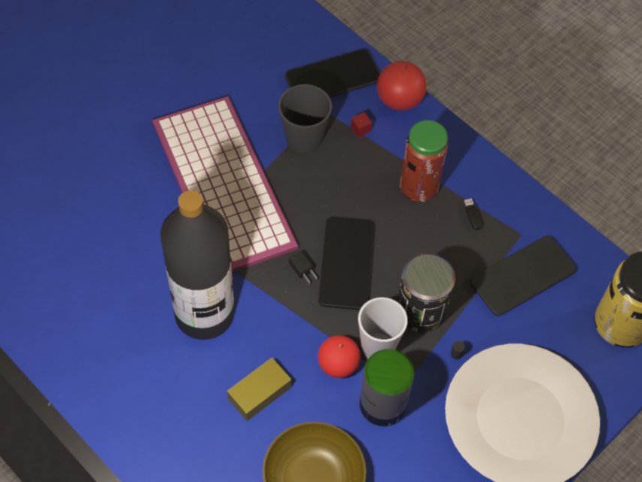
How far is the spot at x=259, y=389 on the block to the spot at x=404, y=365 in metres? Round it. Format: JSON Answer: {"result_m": 0.2}
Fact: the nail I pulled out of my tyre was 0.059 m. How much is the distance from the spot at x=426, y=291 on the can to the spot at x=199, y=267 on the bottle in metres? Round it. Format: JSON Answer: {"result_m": 0.3}
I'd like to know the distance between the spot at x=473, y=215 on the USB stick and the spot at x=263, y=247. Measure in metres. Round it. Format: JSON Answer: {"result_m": 0.3}
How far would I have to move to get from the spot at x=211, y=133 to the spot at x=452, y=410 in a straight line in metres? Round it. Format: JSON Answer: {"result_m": 0.6}
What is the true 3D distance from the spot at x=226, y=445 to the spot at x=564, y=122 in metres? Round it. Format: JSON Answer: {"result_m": 1.5}
